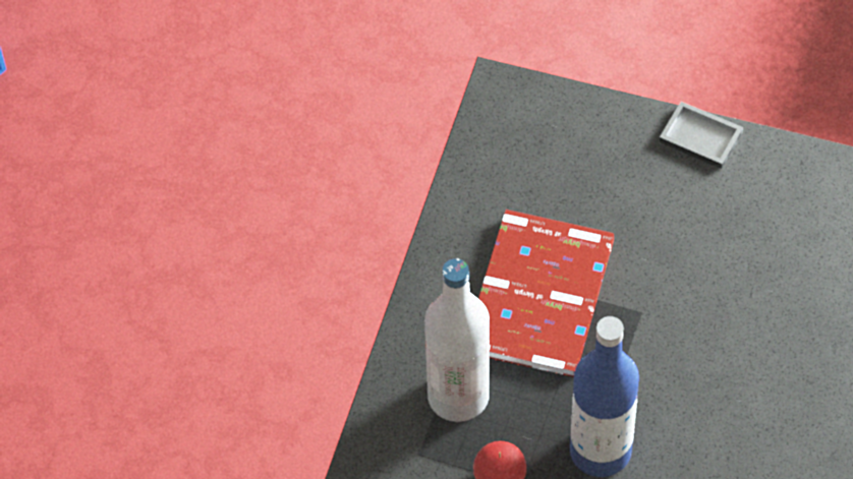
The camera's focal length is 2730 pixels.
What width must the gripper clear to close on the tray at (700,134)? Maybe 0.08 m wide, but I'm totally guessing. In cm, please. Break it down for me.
Depth: about 359.3 cm
Opposite edges: (669, 121), (732, 148)
Size in the image = sqrt((732 - 669)^2 + (148 - 121)^2) = 69 px
Actual size = depth * size in the image / focal length = 359.3 * 69 / 2730 = 9.1 cm
